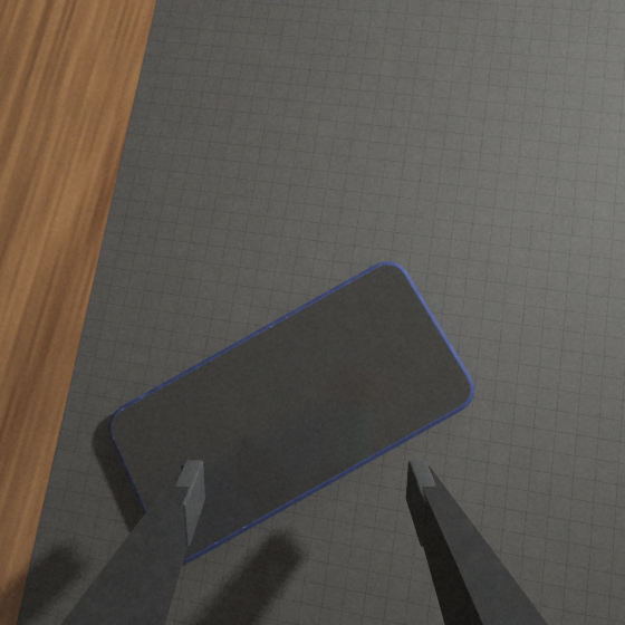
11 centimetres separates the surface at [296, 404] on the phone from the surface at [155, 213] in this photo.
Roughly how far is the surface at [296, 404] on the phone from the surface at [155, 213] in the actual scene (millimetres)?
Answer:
110 mm
